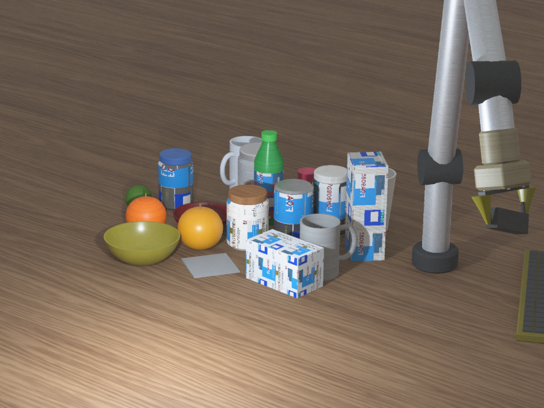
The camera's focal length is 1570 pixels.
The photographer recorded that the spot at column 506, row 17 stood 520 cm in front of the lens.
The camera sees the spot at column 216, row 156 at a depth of 391 cm.
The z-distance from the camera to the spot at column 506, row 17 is 520 cm.
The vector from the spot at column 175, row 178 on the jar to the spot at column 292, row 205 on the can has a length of 33 cm.
